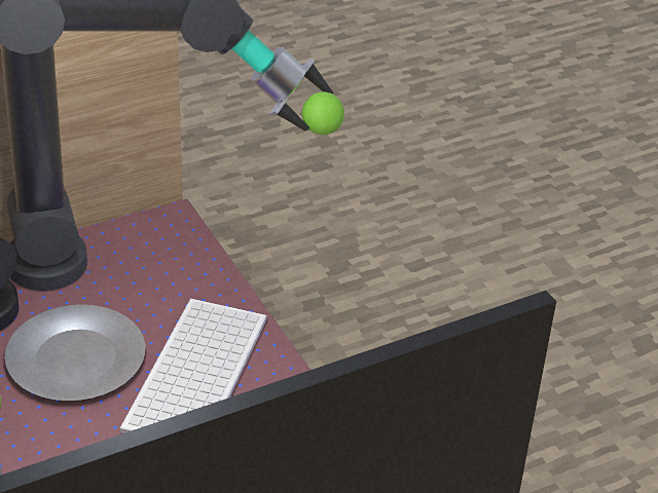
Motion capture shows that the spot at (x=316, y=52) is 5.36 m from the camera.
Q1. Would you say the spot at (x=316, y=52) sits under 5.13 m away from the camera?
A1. nope

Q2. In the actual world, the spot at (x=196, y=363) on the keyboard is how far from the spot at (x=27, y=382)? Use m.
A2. I get 0.29 m.

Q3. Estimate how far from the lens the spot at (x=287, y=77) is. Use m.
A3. The depth is 2.59 m.

